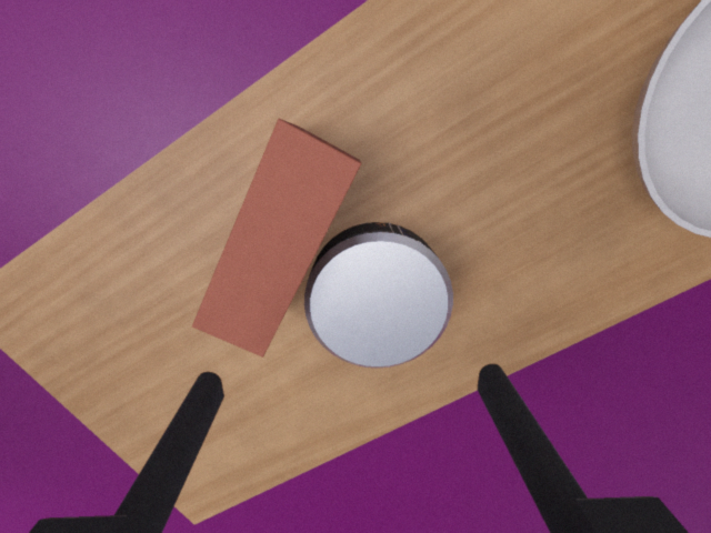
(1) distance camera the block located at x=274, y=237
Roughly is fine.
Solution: approx. 16 cm
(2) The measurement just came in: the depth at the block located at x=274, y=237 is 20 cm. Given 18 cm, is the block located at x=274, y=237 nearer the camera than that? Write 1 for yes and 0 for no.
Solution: 0
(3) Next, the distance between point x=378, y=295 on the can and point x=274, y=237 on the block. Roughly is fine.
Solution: approx. 8 cm
